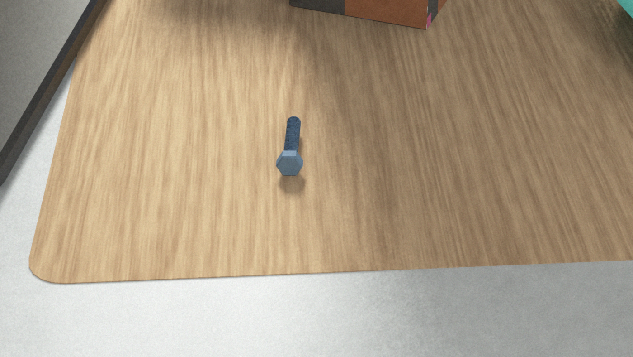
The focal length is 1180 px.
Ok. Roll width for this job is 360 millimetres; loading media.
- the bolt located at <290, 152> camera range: 391 millimetres
